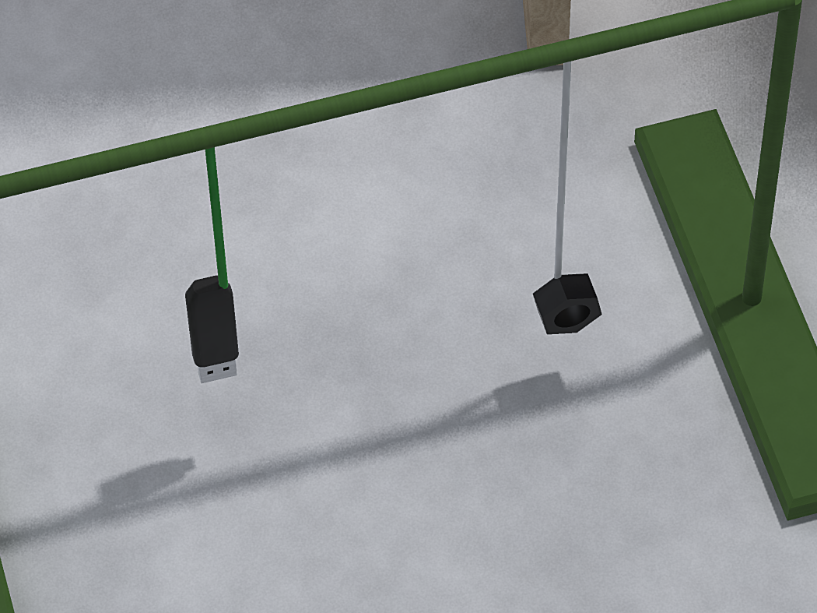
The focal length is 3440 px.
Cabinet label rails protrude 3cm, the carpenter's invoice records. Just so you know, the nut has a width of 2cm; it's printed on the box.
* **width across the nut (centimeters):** 2
